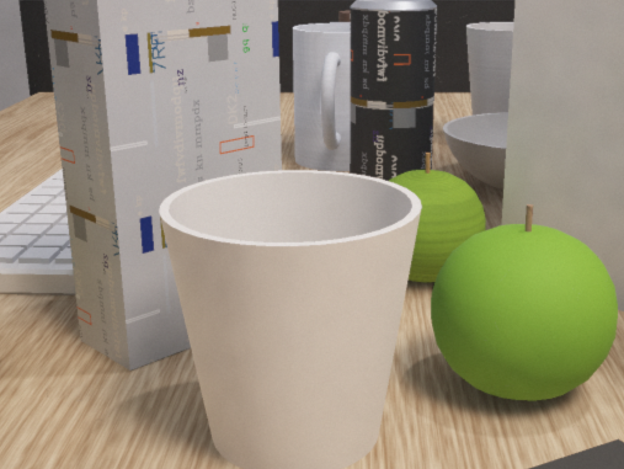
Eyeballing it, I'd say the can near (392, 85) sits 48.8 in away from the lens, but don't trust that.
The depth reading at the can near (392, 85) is 20.8 in.
